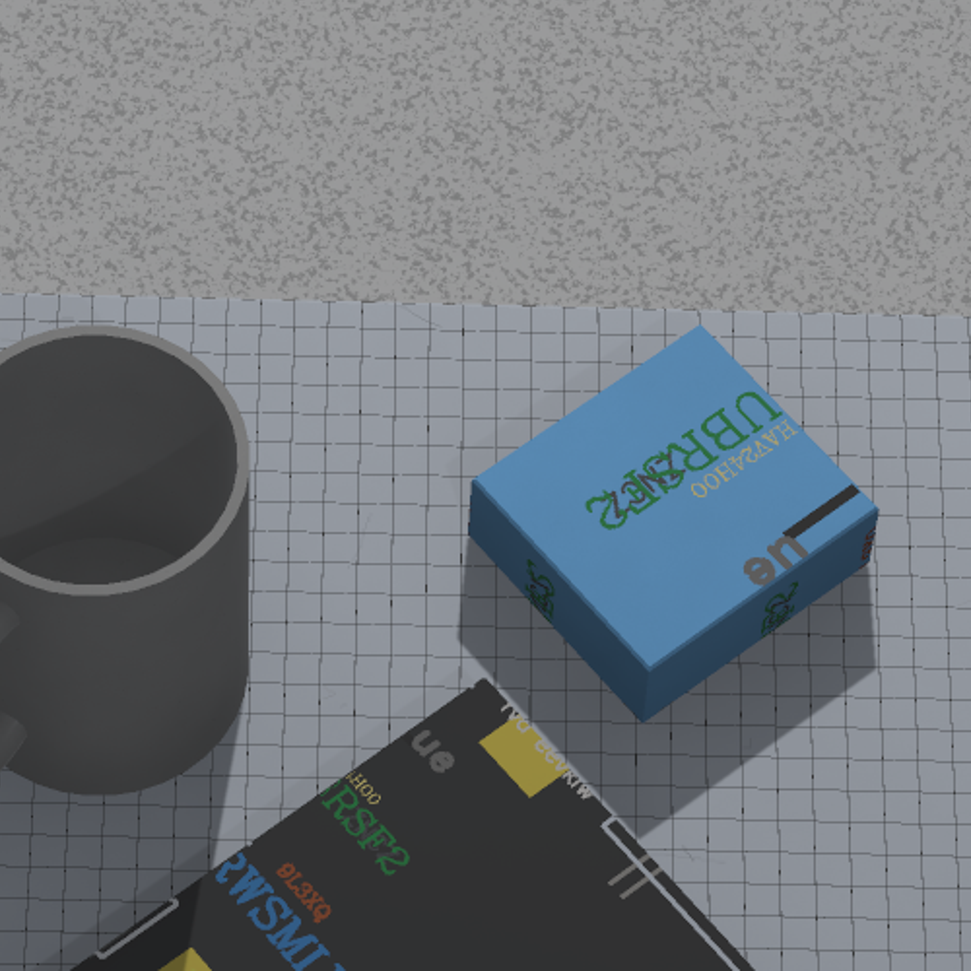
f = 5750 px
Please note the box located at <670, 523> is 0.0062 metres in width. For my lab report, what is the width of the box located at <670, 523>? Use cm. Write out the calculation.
0.0062 metres can't be right, so I'll go by the picture.
Depth ~ 150.6 cm
Edges: (541, 613), (800, 428)
Size in the image = sqrt((800 - 541)**2 + (613 - 428)**2) = 318 px
Actual size = depth * size in the image / focal length = 150.6 * 318 / 5750 = 8.3 cm
